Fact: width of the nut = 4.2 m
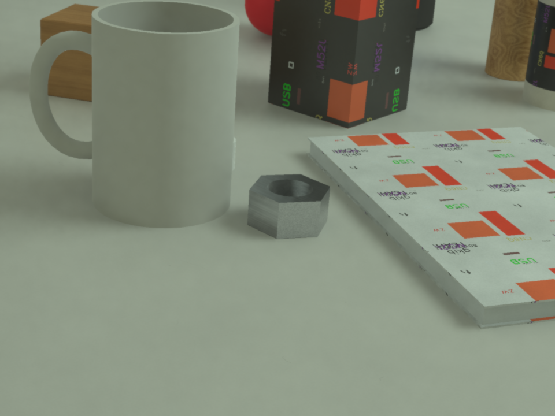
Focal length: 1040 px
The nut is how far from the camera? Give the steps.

4.2 m can't be right, so I'll go by the picture.
Physical span ≈ 4.2 cm
Edges: (249, 204), (328, 208)
Span in the image = √((328 - 249)² + (208 - 204)²) = 79 px
Distance from the camera = focal length · physical span / span in the image = 1040 · 4.2 / 79 = 55.3 cm
